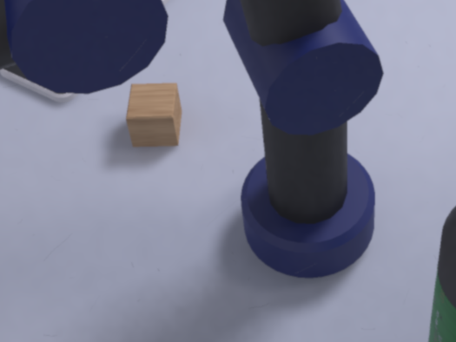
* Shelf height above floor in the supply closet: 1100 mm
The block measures 36 mm across.
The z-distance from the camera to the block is 630 mm.
